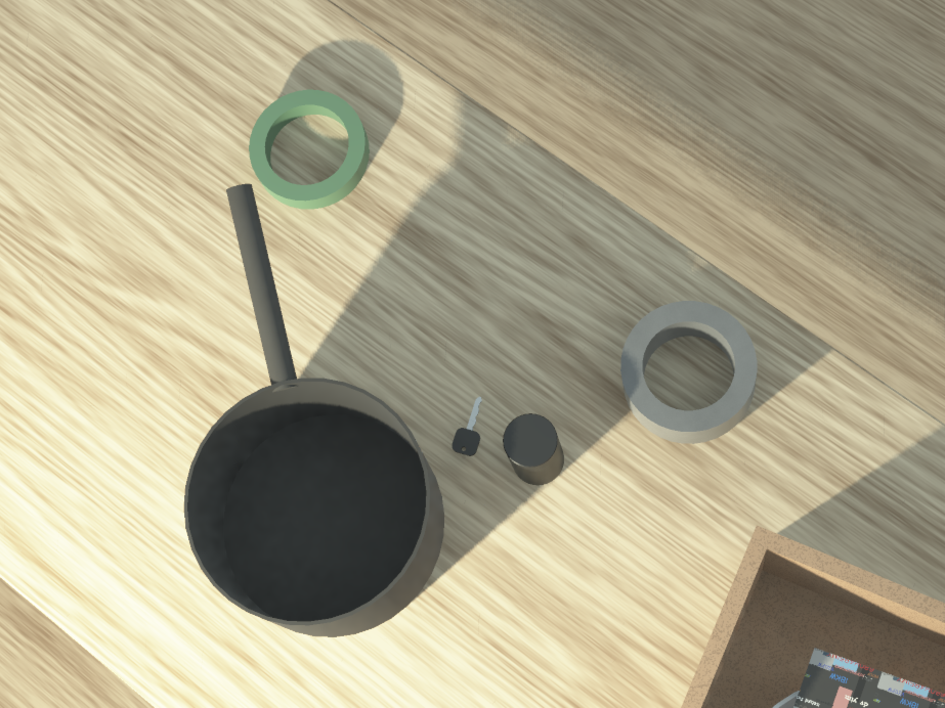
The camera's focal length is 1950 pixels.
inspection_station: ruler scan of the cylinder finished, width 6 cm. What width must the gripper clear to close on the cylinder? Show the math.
Physical span = 6.0 cm, as given
So the width is 6.0 cm.
